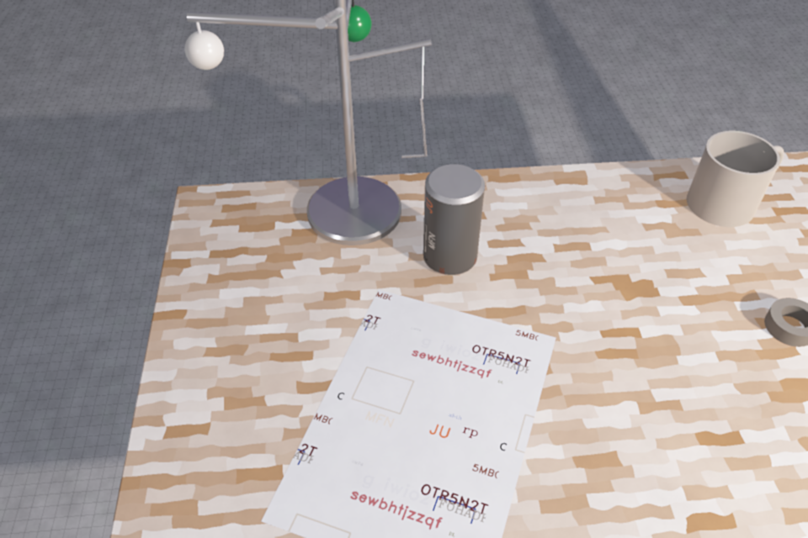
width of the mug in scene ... 8cm.
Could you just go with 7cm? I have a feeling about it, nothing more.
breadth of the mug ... 8cm.
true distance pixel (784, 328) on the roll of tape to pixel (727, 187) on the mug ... 19cm.
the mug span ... 12cm.
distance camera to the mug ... 88cm.
